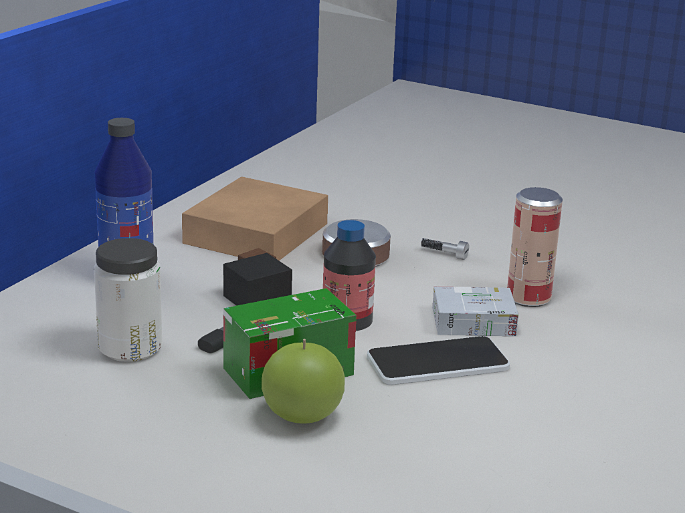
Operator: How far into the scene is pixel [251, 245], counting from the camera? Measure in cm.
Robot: 158.6cm
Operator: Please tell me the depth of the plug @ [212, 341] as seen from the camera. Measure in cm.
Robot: 137cm
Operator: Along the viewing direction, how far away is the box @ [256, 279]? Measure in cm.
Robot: 144.9cm
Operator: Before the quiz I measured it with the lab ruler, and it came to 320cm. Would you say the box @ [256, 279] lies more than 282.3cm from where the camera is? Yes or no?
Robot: yes
